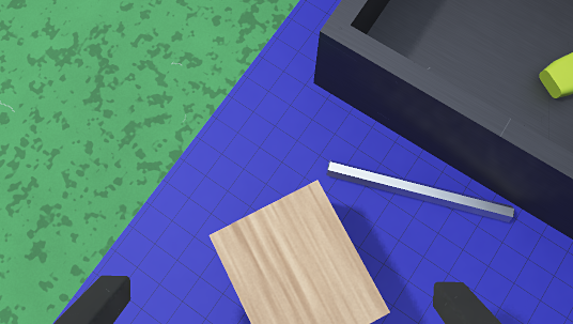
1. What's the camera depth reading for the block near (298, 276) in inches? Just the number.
6.5
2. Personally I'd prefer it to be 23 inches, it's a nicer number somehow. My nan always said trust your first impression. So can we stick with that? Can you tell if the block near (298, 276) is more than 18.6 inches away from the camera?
No.
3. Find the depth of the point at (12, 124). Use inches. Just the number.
8.6
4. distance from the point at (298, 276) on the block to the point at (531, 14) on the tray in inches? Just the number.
6.3
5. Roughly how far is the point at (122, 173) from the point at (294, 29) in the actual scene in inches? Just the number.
3.9
